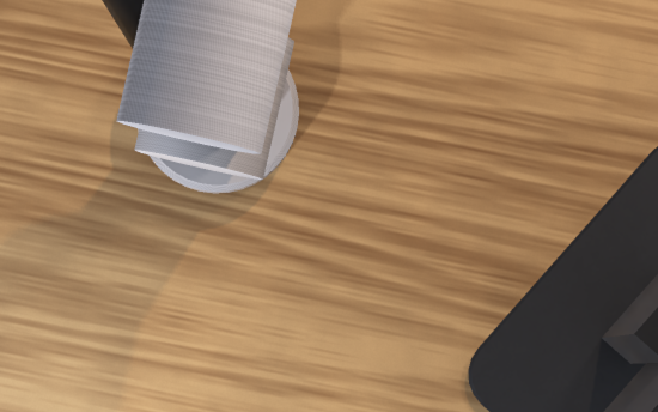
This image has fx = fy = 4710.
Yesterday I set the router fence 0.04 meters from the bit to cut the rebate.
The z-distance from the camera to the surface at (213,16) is 2.49 meters.
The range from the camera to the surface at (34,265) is 3.02 meters.
